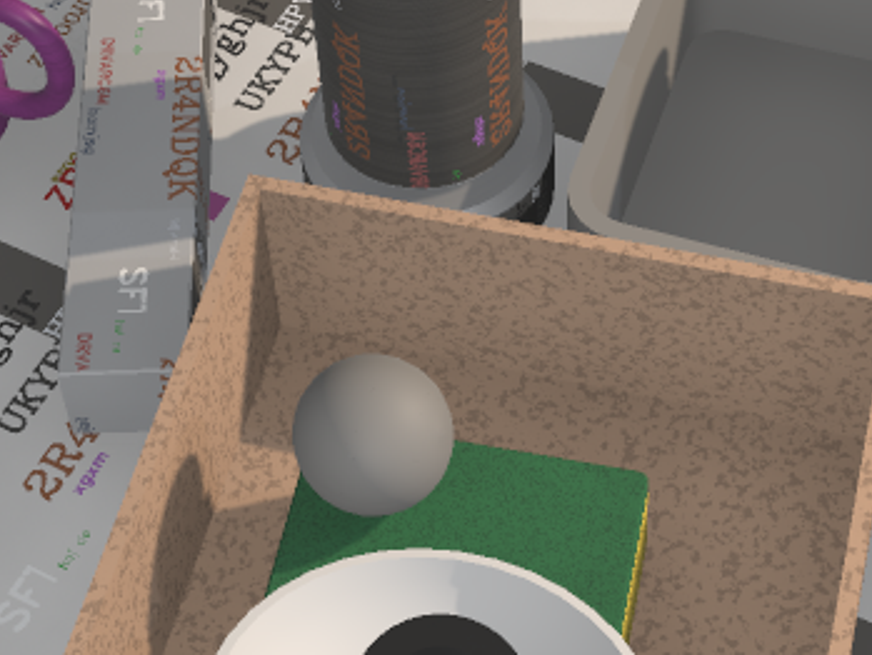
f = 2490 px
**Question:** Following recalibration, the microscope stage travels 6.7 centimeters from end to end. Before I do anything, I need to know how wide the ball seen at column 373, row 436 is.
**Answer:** It's about 4.5 centimeters across.

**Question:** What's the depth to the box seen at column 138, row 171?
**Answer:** The camera is 83.5 centimeters from the box seen at column 138, row 171.

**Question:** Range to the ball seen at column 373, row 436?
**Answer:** 69.6 centimeters.

